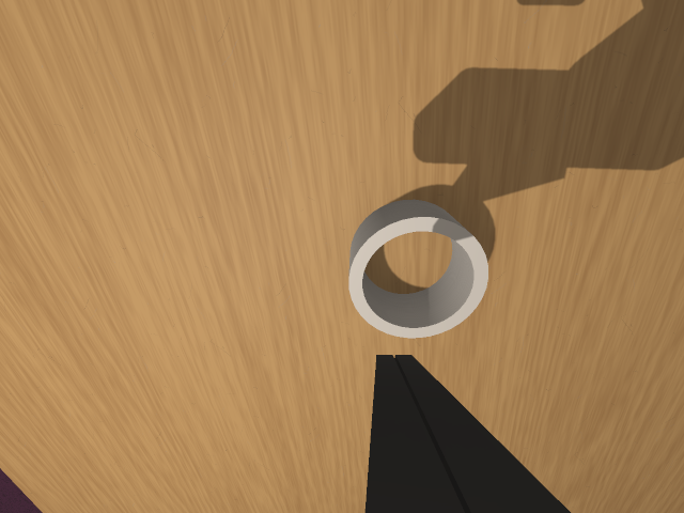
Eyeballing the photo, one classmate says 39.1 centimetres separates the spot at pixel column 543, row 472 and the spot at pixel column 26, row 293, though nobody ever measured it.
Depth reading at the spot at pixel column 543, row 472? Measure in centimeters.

35.2 centimetres

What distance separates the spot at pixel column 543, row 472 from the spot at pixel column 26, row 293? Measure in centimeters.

60.2 centimetres

